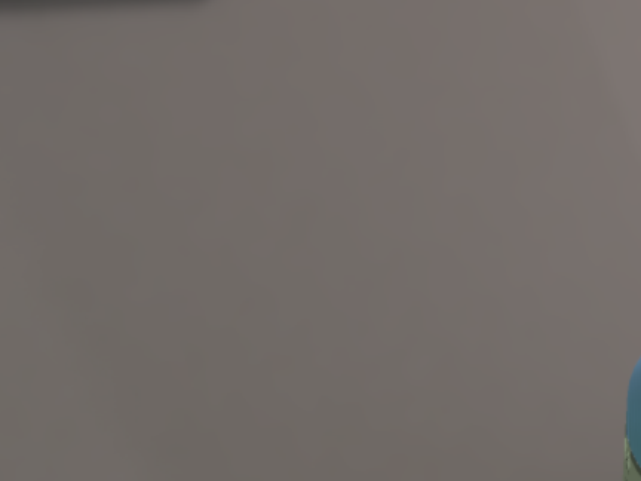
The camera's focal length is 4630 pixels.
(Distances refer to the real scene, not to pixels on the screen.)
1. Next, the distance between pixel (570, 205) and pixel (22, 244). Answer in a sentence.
Taking depth into account, pixel (570, 205) and pixel (22, 244) are 0.19 m apart.
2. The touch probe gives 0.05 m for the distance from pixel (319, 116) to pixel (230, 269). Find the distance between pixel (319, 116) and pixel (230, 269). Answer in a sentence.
The vector from pixel (319, 116) to pixel (230, 269) has a length of 0.05 m.
